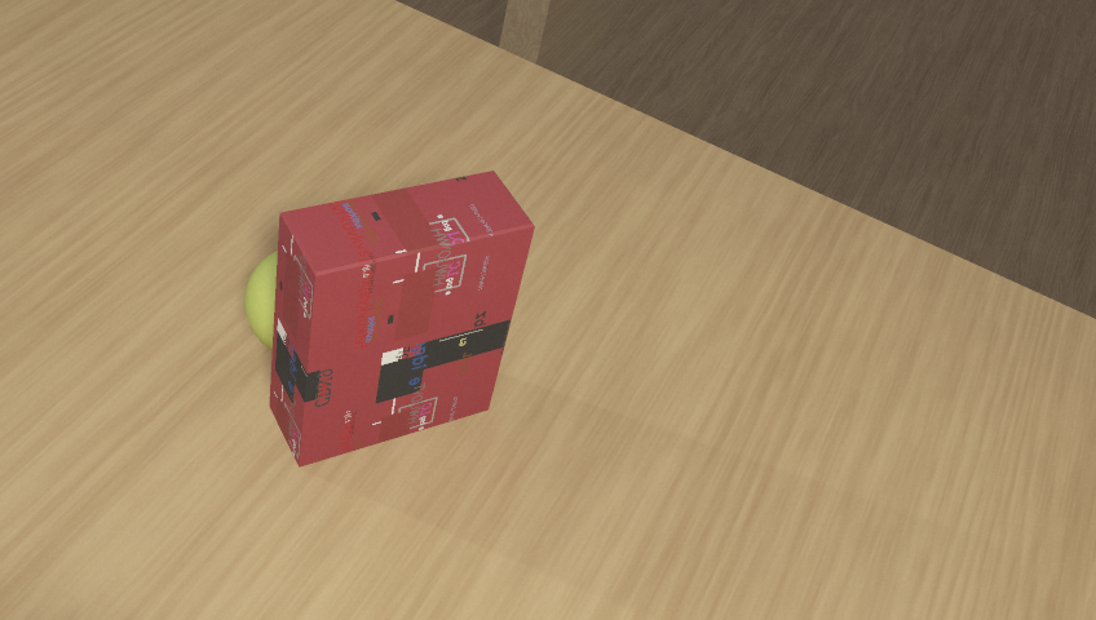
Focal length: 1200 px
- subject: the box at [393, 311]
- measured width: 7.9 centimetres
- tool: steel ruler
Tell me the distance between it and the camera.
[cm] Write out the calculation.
Real span ~ 7.9 cm (from the question)
Opposite edges: (272, 343), (517, 294)
Apparent span = sqrt((517 - 272)**2 + (343 - 294)**2) = 250 px
Depth = focal length * real span / apparent span = 1200 * 7.9 / 250 = 37.9 cm
